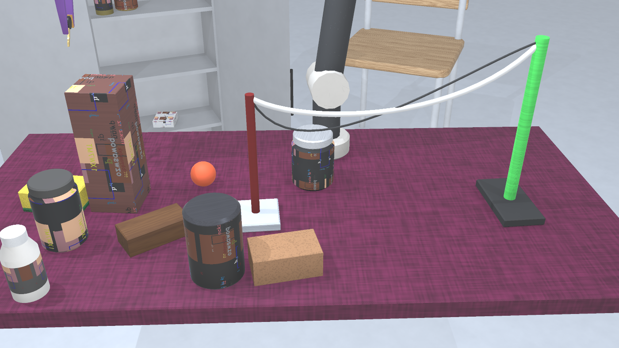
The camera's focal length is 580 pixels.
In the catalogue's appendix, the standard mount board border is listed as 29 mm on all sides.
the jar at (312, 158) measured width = 70 mm
